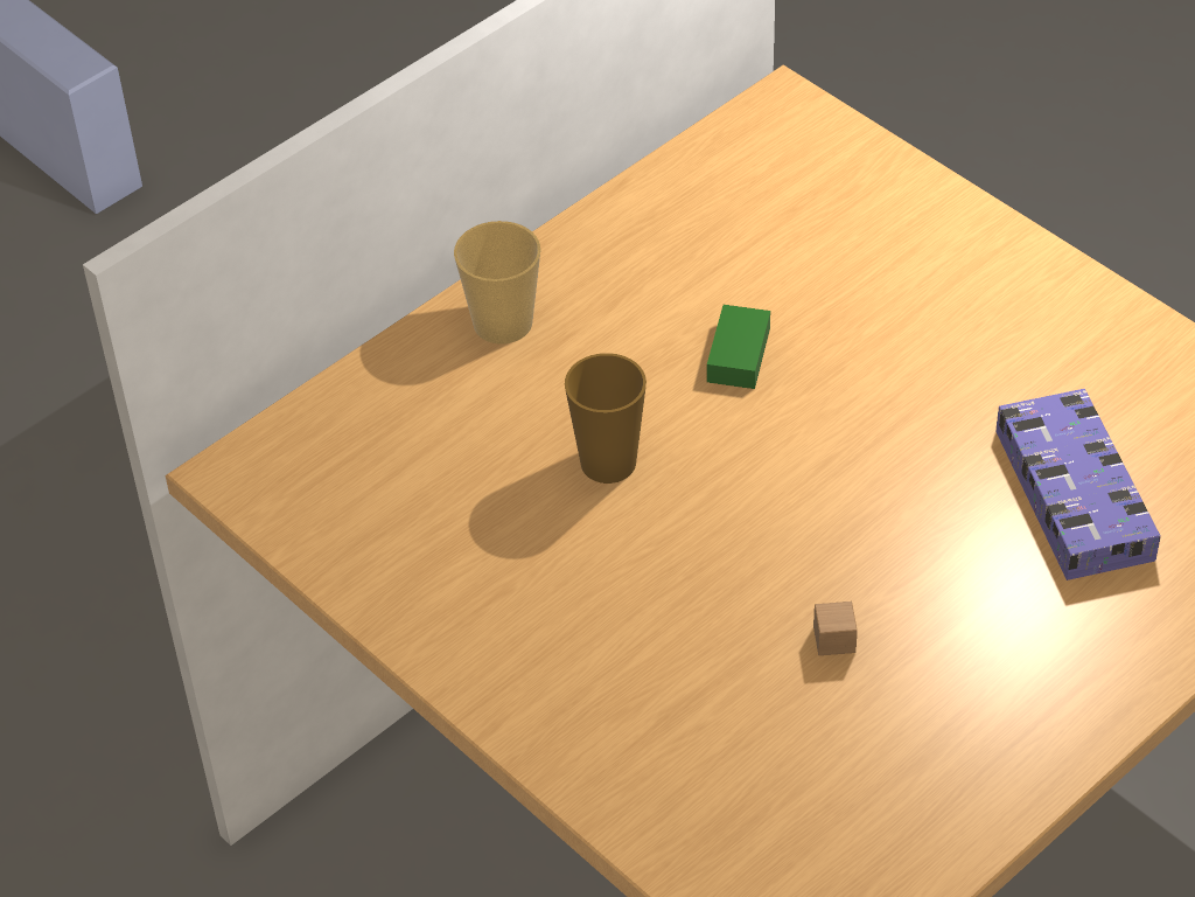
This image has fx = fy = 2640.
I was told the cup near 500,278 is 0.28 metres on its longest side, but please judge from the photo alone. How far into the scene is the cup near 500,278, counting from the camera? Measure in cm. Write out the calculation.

Real size ≈ 11.9 cm
Edges: (497, 221), (497, 342)
Apparent size = 342 − 221 = 121 px
Distance from the camera = focal length × real size / apparent size = 2640 × 11.9 / 121 = 259.6 cm
